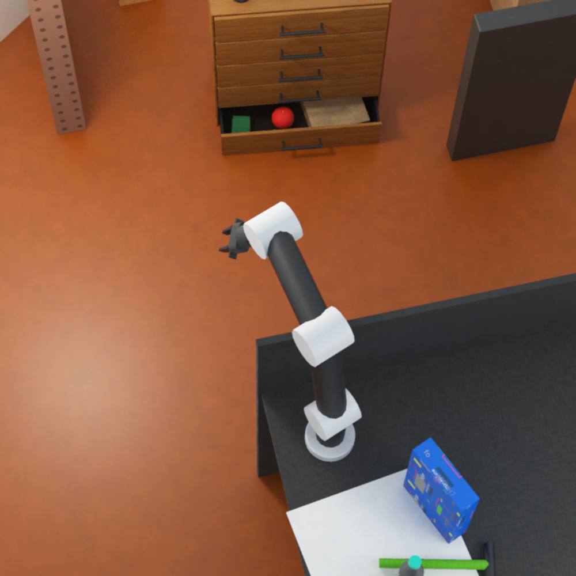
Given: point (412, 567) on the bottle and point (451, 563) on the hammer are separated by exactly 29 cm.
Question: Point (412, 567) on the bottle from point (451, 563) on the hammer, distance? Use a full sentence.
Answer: The direct distance between point (412, 567) on the bottle and point (451, 563) on the hammer works out to 29 cm.

